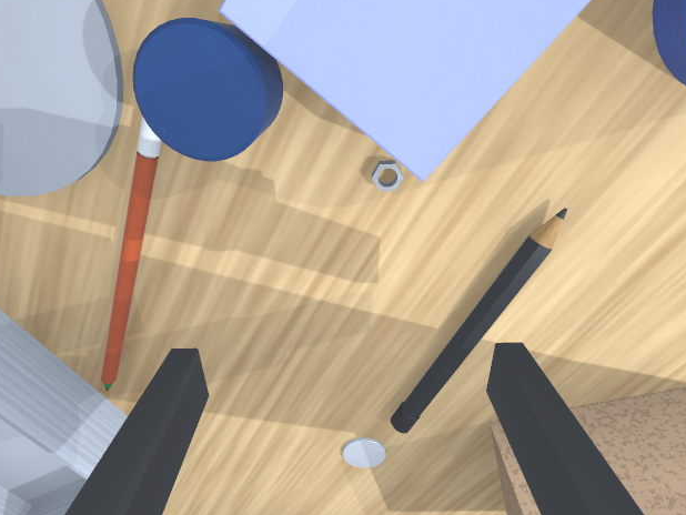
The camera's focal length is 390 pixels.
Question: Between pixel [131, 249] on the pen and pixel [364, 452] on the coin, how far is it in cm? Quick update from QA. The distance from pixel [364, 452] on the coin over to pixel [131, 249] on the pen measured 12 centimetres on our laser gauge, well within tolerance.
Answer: I get 12 centimetres.

